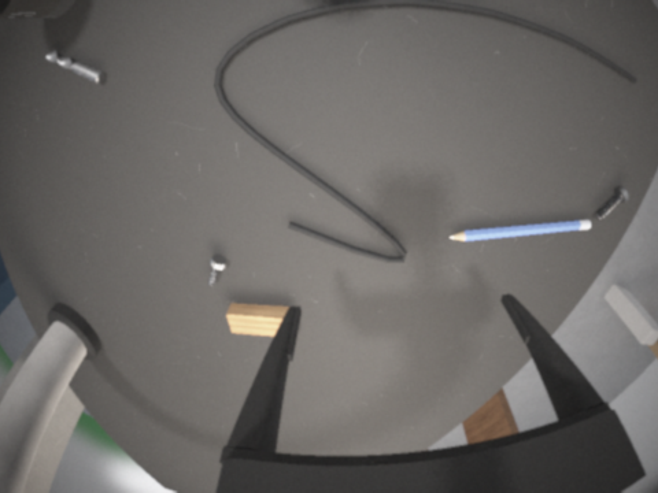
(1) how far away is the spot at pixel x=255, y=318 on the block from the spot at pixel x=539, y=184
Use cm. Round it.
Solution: 24 centimeters.
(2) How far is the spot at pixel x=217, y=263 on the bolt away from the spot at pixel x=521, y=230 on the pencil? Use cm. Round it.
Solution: 22 centimeters.
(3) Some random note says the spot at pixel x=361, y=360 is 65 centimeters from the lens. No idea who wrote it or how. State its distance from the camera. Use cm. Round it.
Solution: 27 centimeters.
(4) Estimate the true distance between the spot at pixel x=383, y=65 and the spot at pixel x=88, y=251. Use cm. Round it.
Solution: 29 centimeters.
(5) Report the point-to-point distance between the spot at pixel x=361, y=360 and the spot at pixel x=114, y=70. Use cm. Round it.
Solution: 32 centimeters.
